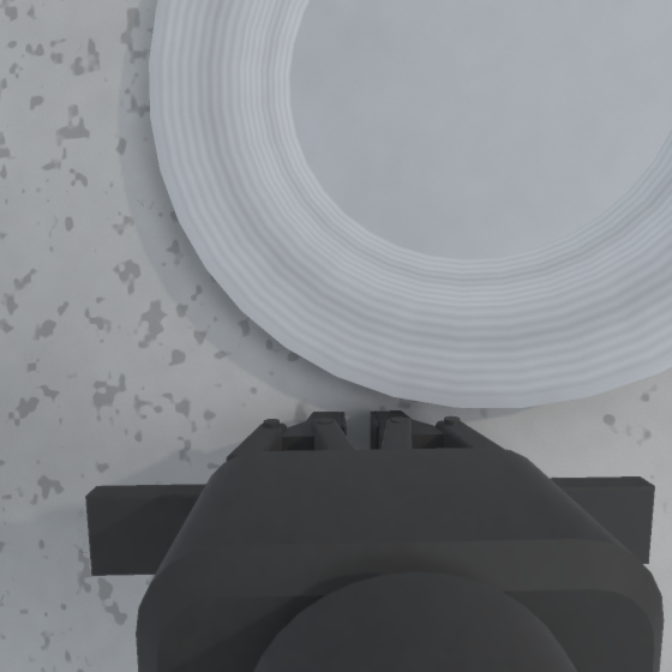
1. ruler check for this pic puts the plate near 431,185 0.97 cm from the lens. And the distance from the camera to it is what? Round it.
Roughly 15 cm. The 0.97 cm figure must have the wrong number or unit.
